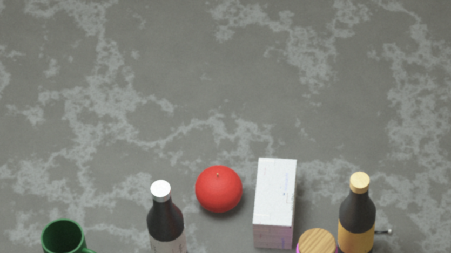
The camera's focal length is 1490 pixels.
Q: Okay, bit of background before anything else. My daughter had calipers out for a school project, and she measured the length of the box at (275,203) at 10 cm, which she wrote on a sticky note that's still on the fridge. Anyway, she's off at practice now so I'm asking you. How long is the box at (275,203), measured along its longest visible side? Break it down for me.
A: Physical size = 10.0 cm (given)
No estimate is needed, so the answer is 10.0 cm.
